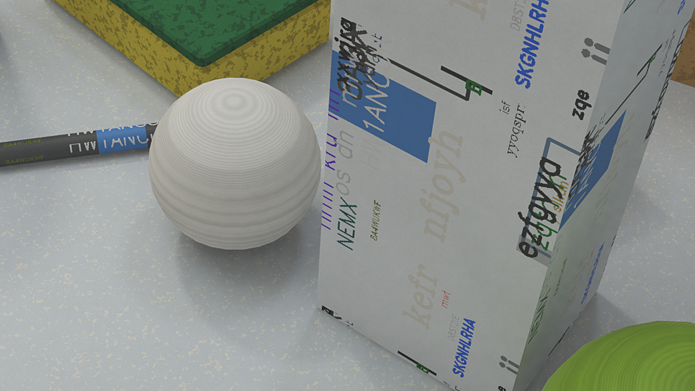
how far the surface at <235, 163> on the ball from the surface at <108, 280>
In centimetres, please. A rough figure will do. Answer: 6
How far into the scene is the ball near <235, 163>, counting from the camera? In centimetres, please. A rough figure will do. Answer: 37
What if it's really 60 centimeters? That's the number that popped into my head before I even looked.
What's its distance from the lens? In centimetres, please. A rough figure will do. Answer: 37
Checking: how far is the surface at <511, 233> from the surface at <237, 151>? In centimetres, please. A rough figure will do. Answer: 10
